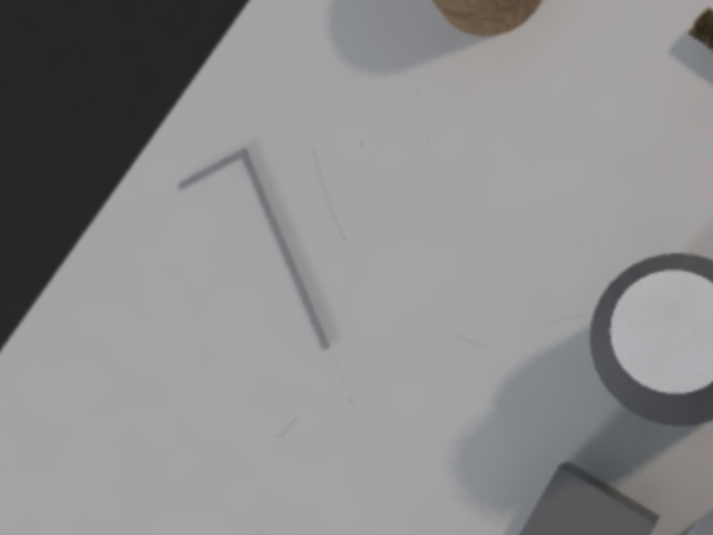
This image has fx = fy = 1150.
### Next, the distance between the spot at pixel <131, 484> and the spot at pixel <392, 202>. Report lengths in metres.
0.151

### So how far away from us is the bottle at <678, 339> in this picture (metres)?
0.282

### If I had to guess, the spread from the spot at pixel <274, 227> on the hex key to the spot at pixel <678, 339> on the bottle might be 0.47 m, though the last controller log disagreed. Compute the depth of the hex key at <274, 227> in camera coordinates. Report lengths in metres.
0.446

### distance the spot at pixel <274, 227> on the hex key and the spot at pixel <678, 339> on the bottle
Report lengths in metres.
0.2

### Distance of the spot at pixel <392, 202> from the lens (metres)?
0.436

